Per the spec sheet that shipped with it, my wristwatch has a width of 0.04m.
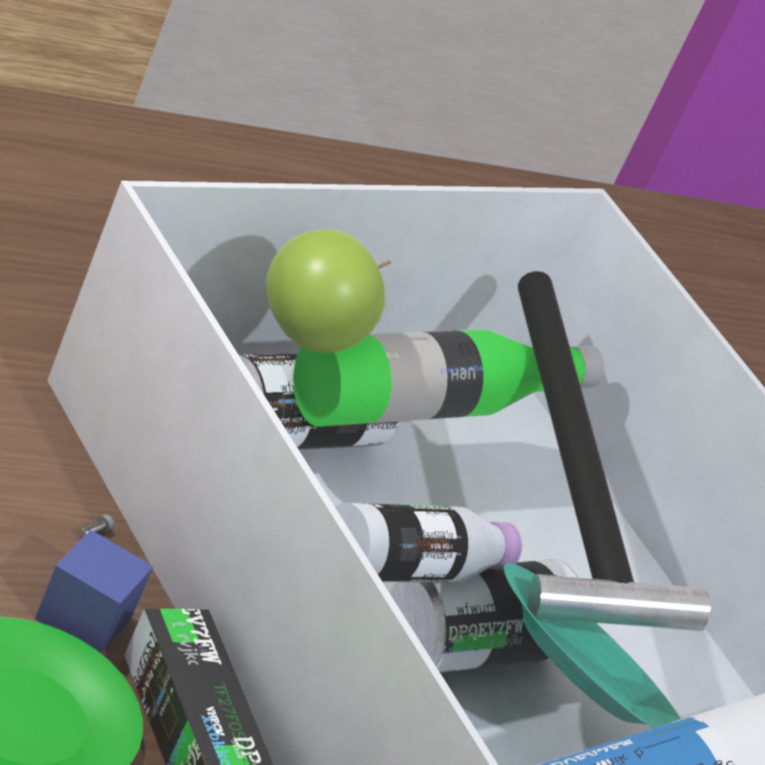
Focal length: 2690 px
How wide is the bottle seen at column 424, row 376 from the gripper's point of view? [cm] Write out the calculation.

Depth ~ 181.5 cm
Endpoints: (415, 332), (420, 419)
Apparent size = sqrt((420 - 415)**2 + (419 - 332)**2) = 87 px
Actual size = depth * apparent size / focal length = 181.5 * 87 / 2690 = 5.9 cm
